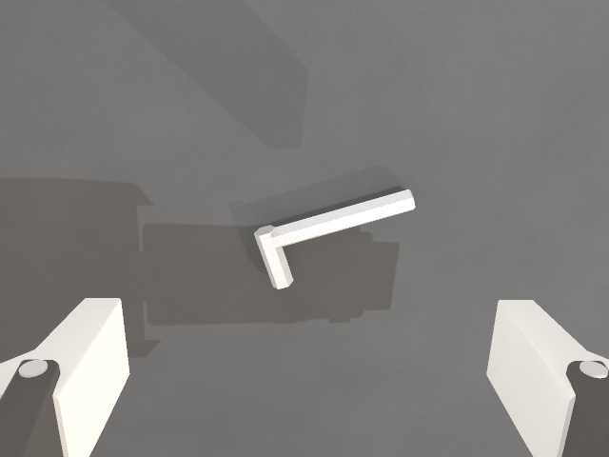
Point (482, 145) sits 14.6 centimetres from the camera.
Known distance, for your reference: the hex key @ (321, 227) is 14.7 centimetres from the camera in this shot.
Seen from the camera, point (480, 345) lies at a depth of 17.3 centimetres.
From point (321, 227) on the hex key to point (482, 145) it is 5 centimetres.
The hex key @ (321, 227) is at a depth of 14.7 centimetres.
